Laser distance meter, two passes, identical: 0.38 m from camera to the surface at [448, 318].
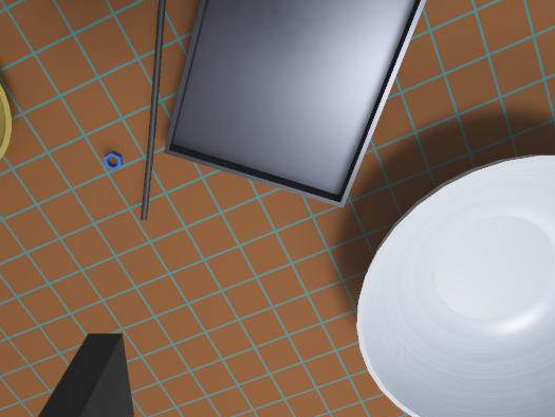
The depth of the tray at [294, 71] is 0.319 m.
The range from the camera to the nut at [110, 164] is 0.344 m.
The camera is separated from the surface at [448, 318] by 0.38 m.
